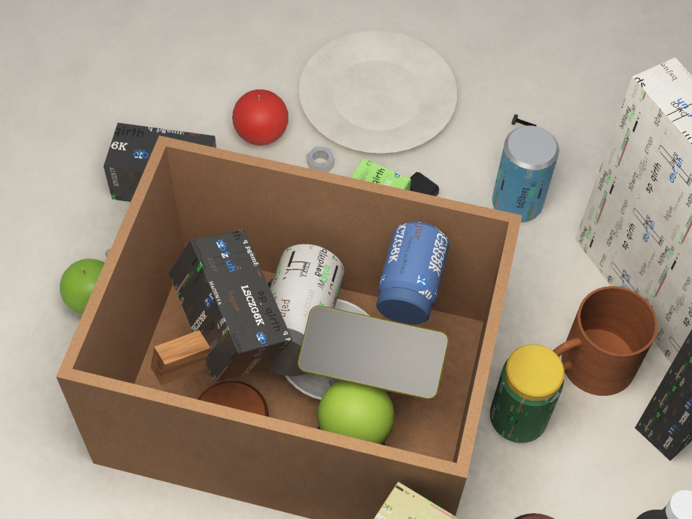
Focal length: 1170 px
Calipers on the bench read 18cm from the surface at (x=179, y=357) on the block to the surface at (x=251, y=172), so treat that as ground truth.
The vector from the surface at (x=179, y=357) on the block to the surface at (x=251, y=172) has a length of 18cm.
